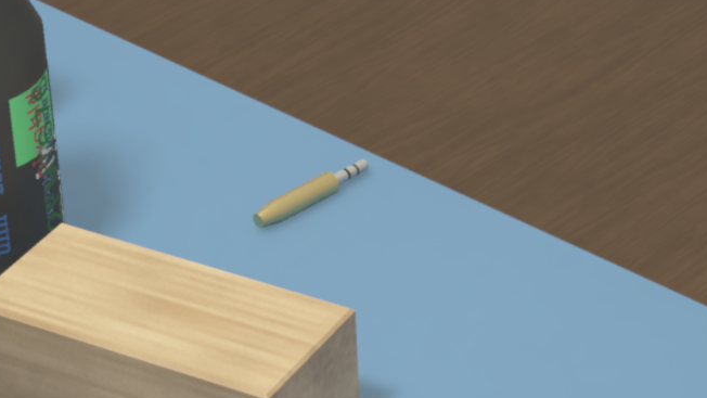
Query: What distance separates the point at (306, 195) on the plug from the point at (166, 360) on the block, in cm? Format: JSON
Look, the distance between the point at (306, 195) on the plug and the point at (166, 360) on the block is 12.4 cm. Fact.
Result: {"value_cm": 12.4}
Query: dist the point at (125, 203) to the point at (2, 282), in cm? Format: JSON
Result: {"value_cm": 9.7}
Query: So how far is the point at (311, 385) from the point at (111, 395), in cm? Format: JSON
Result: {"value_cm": 5.1}
